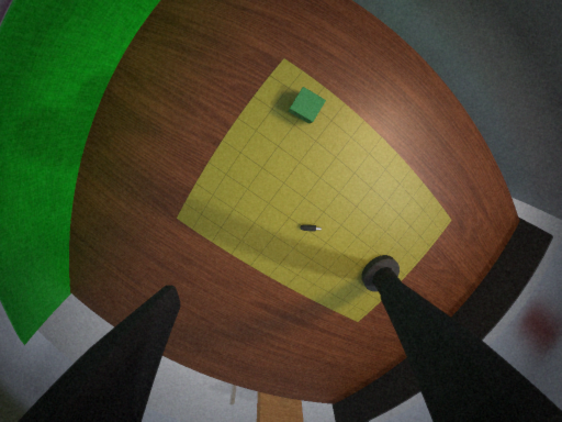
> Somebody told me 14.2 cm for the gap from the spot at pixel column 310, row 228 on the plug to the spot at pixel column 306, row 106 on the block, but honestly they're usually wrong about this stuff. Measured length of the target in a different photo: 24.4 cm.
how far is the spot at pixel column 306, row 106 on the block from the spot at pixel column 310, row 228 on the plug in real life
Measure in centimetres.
21.2
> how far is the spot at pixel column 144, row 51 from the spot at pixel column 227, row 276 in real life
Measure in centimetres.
49.8
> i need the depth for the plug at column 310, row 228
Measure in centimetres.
39.6
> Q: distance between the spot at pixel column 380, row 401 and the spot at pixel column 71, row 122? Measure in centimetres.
123.7
